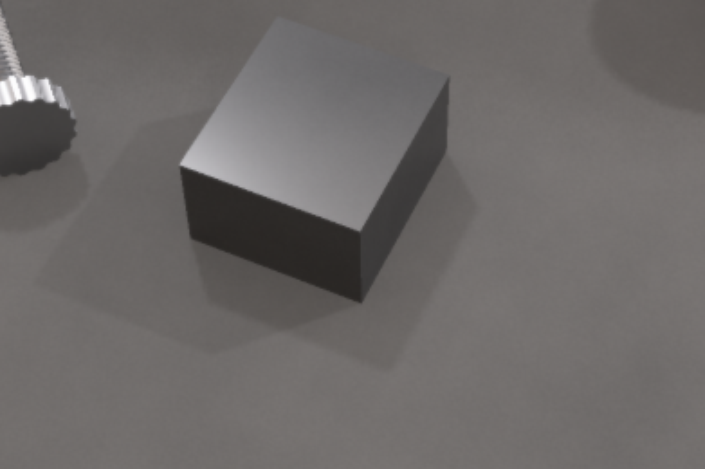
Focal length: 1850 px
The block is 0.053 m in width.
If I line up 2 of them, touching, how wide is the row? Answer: That comes to 0.106 m.
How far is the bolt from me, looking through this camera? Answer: 0.43 m.
